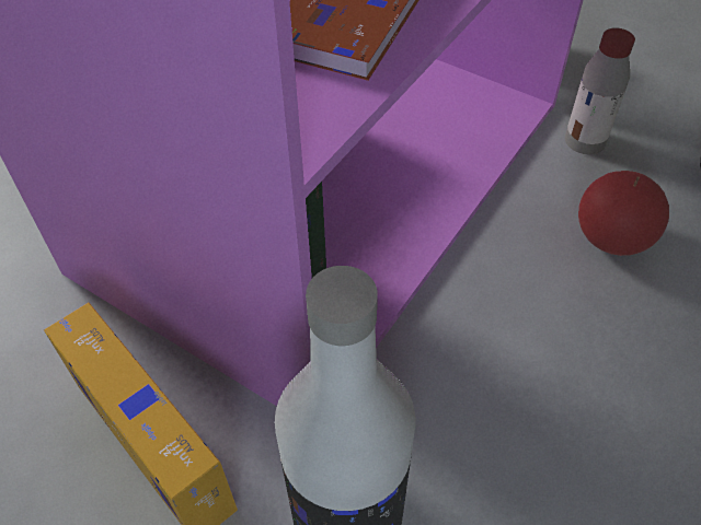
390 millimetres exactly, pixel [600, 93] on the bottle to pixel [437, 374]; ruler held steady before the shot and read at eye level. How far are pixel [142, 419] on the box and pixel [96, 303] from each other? 243 millimetres
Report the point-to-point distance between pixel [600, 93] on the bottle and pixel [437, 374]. 390 millimetres
